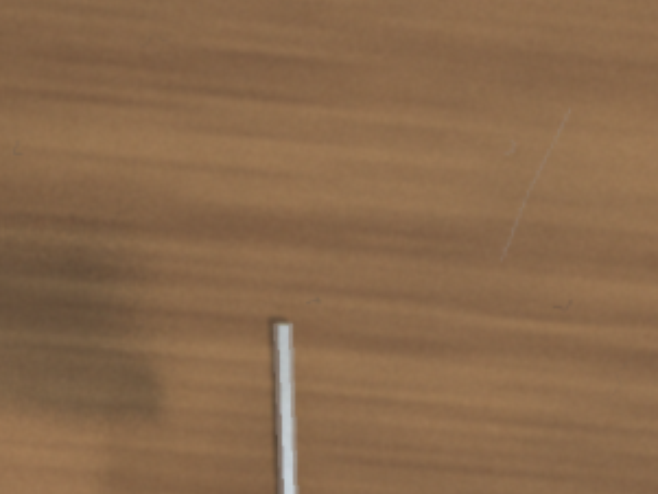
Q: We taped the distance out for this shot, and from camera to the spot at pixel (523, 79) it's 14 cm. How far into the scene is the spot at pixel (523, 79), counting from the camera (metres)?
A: 0.14 m.
